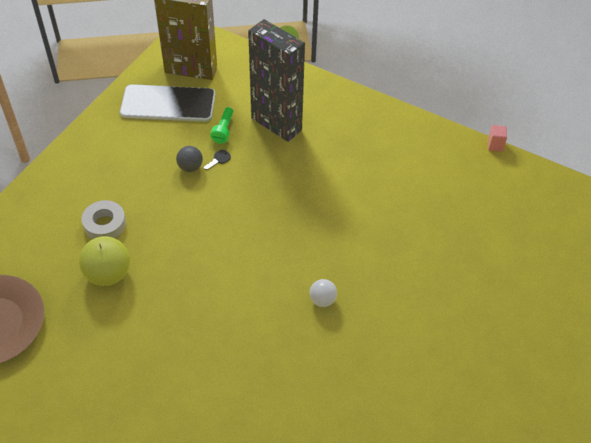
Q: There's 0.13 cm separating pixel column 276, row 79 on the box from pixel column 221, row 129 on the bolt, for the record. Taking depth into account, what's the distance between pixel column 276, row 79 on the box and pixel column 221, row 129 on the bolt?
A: Roughly 0.13 m. The 0.13 cm figure must have the wrong number or unit.
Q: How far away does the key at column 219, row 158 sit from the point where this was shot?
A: 1.39 m
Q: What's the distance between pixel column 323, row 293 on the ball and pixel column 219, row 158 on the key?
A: 0.33 m
